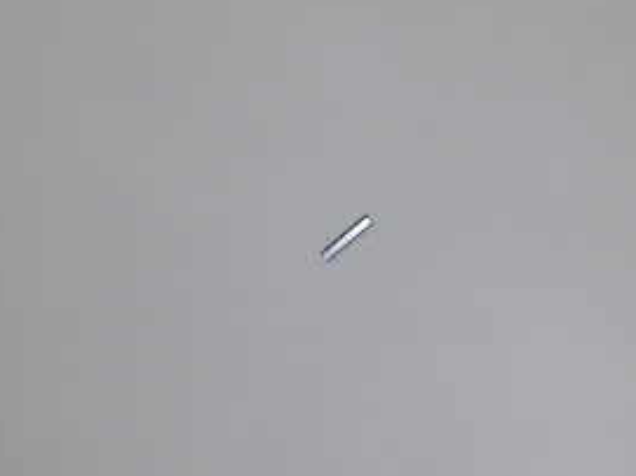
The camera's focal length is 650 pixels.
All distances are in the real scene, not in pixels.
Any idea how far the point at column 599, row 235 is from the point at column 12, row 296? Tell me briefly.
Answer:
About 34 cm, straight-line.
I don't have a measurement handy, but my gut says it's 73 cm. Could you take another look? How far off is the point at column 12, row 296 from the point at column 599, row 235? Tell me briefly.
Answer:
Estimated: 34 cm.
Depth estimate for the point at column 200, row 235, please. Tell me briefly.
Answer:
About 38 cm.
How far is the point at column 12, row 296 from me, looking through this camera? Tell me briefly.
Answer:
Depth: 39 cm.
